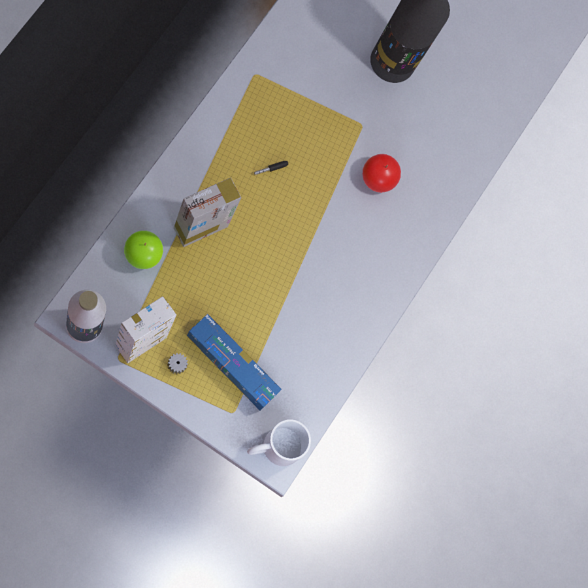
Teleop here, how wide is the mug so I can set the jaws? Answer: 0.08 m
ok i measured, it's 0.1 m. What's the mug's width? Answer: 0.1 m
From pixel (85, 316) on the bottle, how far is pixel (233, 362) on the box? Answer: 0.34 m
